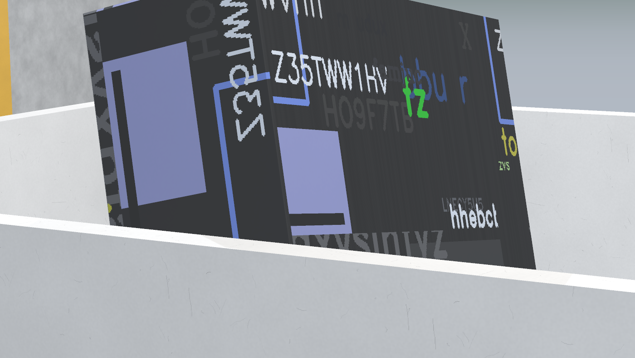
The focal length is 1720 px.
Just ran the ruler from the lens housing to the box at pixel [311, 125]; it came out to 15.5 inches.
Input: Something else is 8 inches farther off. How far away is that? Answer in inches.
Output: Going by the figure you gave, it's 23.5 inches.
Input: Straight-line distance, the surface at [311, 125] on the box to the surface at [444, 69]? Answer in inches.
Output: It comes to 3 inches.
